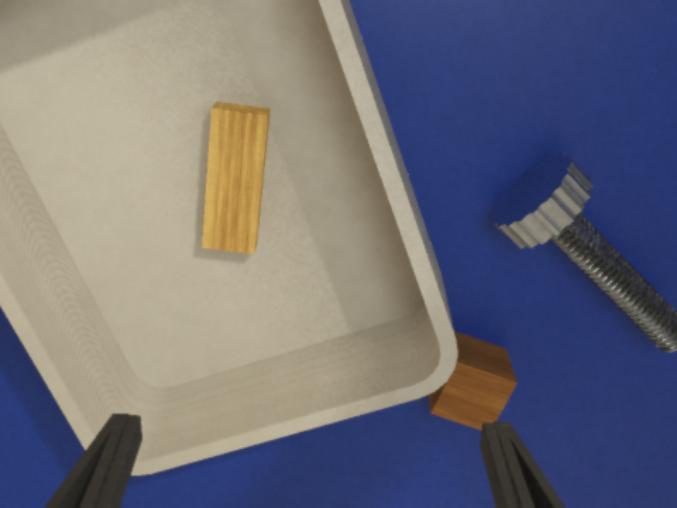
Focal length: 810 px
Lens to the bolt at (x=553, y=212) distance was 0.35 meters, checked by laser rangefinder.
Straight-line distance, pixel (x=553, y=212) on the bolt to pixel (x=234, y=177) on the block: 0.145 meters.
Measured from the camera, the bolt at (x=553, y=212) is 0.35 meters away.
